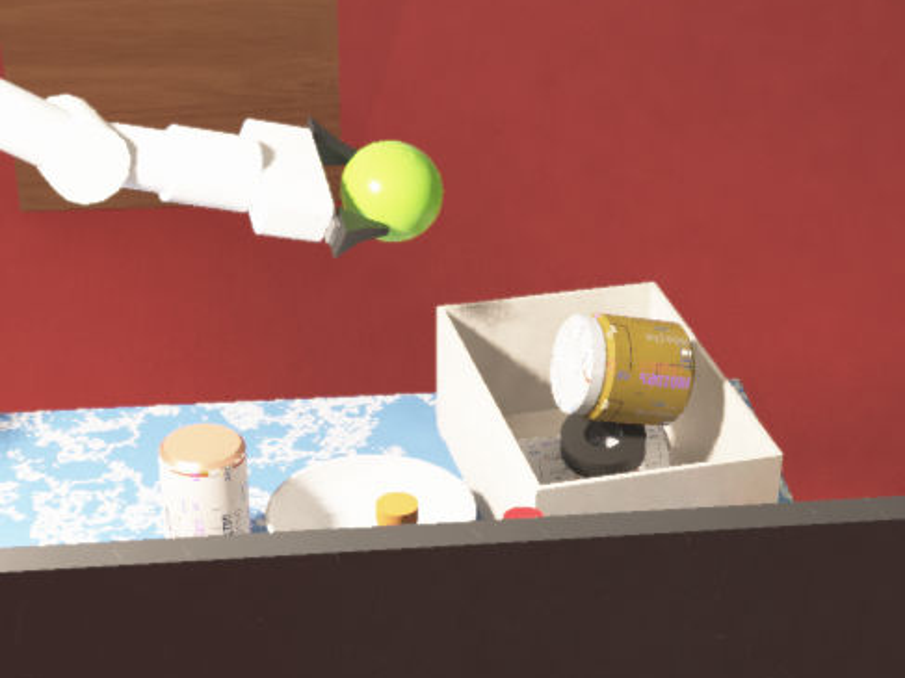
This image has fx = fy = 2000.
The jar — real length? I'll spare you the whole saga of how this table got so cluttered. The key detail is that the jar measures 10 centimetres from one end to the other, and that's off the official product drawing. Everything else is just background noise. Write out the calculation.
Physical span ≈ 10.0 cm (given)
No estimate is needed, so the answer is 10.0 cm.
